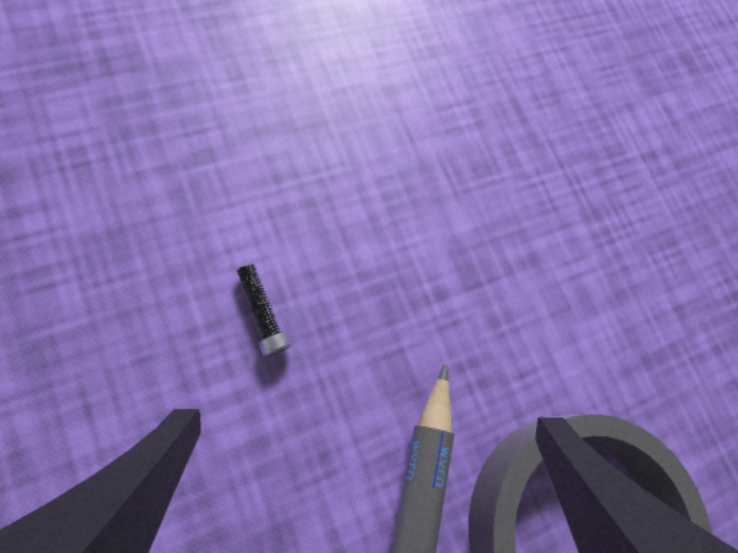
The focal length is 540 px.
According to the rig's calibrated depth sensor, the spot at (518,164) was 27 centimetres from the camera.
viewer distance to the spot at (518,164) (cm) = 27
